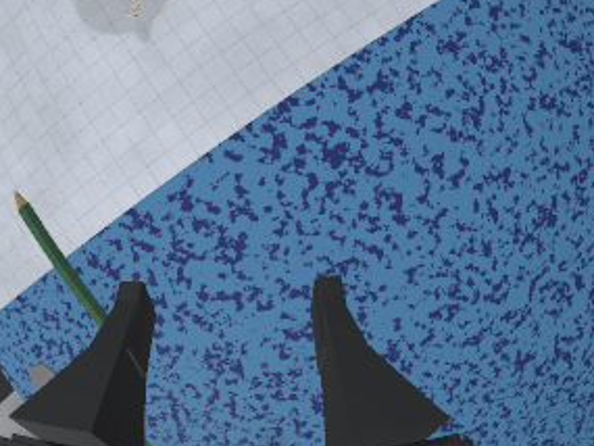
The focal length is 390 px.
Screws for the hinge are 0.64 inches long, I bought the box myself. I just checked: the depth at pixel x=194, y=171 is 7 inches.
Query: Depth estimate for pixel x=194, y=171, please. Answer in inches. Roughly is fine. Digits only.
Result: 7
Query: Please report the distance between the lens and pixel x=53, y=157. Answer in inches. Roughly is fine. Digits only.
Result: 7
